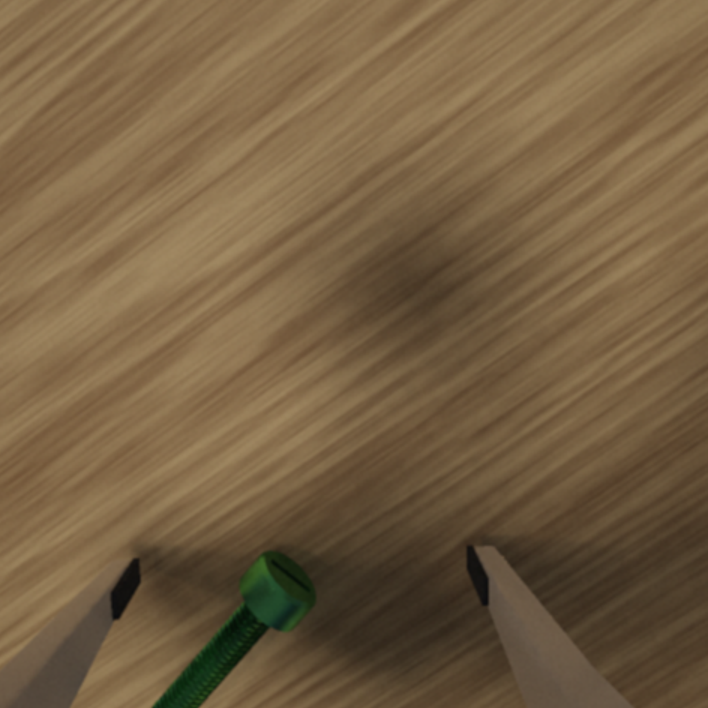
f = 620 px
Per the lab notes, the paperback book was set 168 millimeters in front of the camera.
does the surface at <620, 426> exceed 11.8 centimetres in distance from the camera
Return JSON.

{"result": true}

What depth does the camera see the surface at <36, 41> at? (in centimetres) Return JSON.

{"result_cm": 14.8}

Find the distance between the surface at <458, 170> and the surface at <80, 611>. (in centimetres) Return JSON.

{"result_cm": 13.3}

